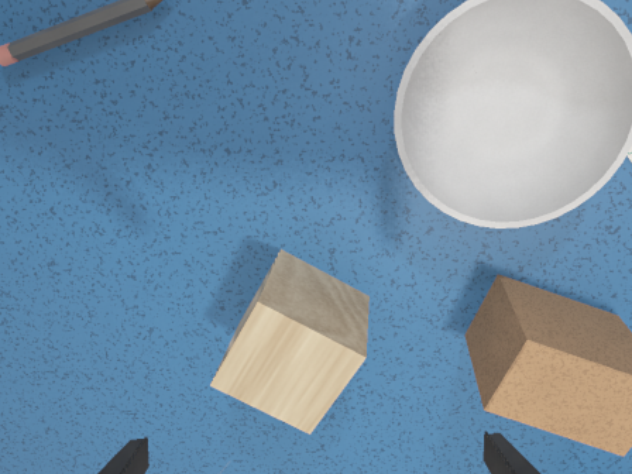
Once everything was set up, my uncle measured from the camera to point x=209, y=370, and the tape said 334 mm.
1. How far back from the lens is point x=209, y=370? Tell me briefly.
It's 334 mm away.
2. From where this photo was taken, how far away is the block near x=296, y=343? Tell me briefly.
245 mm from the camera.
